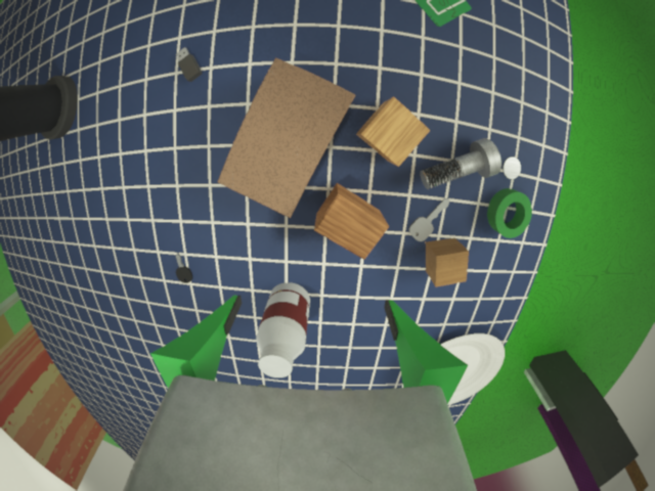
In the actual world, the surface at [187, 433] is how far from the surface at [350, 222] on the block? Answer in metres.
approx. 0.188 m

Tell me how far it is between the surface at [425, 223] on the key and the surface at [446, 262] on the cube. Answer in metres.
approx. 0.047 m

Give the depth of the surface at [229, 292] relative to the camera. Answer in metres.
approx. 0.318 m

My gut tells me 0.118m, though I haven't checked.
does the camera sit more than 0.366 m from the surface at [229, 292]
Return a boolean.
false

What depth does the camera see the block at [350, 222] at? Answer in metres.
approx. 0.226 m

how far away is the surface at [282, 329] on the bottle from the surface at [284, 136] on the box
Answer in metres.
approx. 0.165 m

